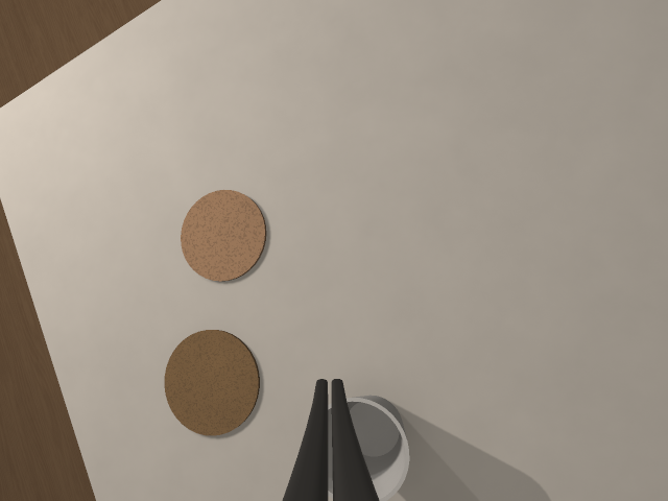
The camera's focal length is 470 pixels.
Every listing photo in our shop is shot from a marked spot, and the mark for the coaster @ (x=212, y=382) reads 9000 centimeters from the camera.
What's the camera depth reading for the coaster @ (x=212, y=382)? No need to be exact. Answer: Roughly 46 centimeters. The 9000 centimeters figure must have the wrong number or unit.
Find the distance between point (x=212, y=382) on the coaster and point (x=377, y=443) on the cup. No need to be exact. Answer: approx. 17 centimeters
